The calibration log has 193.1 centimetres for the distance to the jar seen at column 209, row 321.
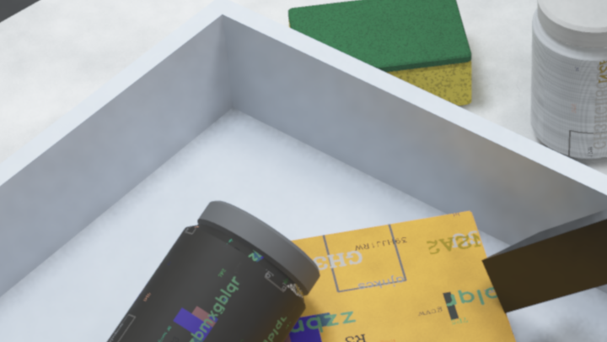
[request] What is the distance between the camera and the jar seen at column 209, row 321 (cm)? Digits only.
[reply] 193.1
